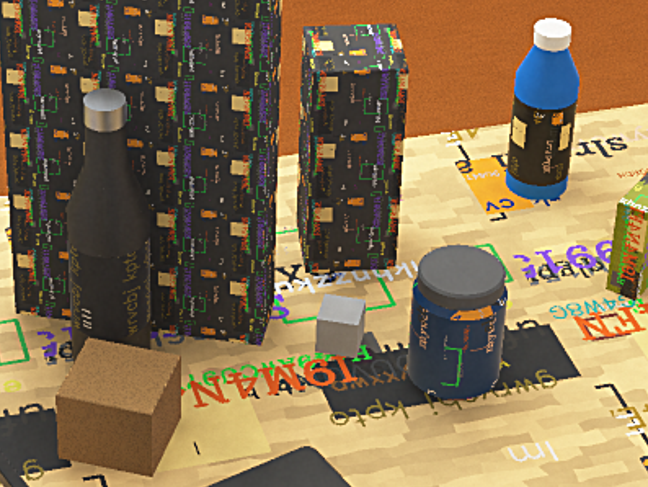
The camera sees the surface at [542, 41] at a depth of 1.75 metres.
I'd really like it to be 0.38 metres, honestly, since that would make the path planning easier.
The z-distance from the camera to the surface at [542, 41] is 1.75 metres.
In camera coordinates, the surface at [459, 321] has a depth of 1.56 metres.
